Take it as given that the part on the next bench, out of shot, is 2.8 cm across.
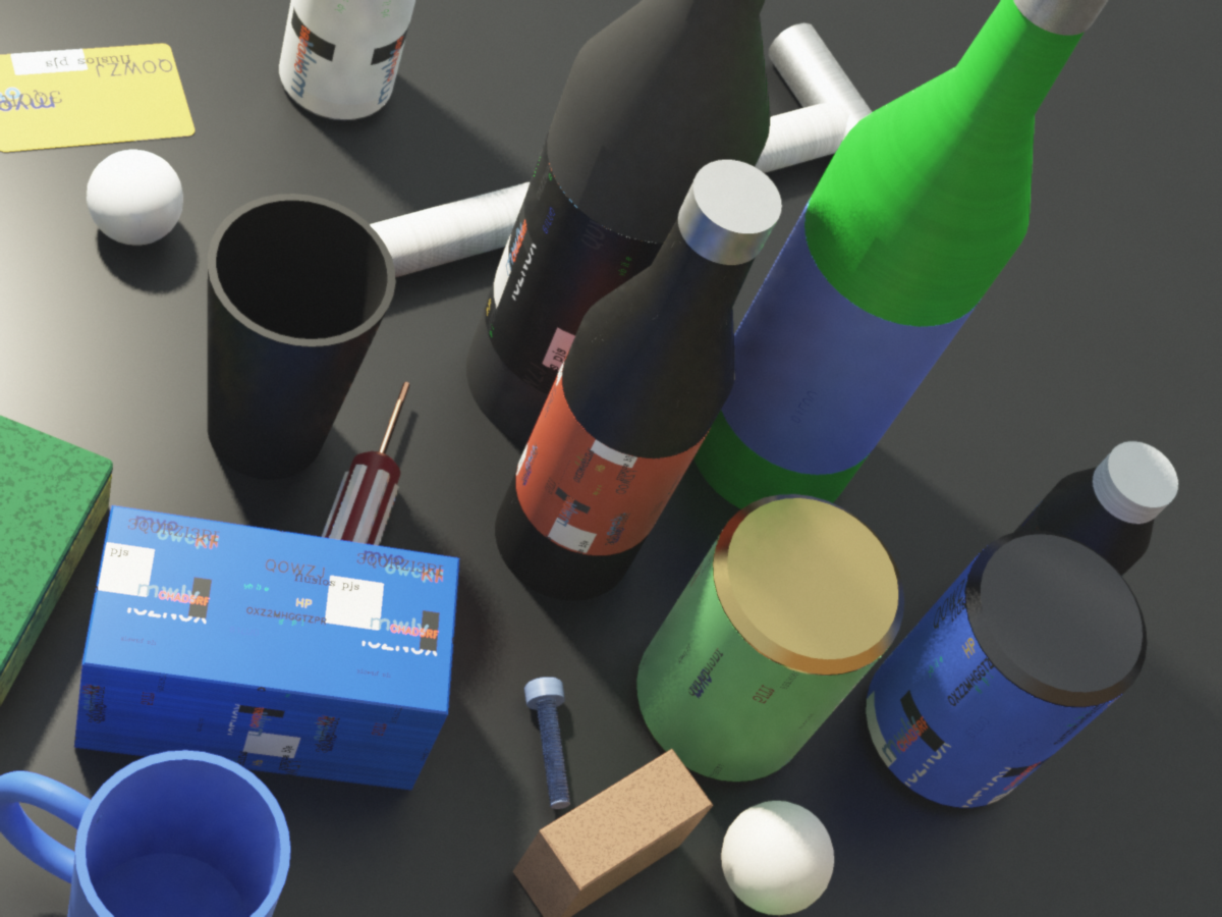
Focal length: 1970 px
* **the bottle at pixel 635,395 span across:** 5.8 cm
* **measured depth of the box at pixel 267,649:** 68.6 cm
